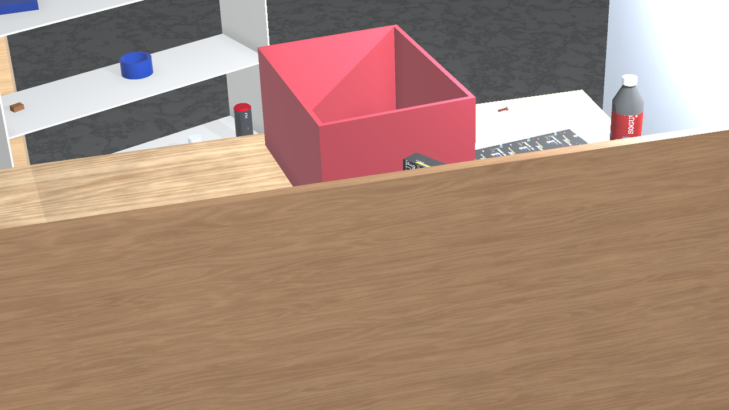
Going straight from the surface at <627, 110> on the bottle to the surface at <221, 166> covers 0.82 m.
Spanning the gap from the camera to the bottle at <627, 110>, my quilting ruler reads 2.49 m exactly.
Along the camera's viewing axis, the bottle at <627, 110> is 2.49 m out.
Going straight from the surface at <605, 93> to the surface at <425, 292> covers 1.19 m.
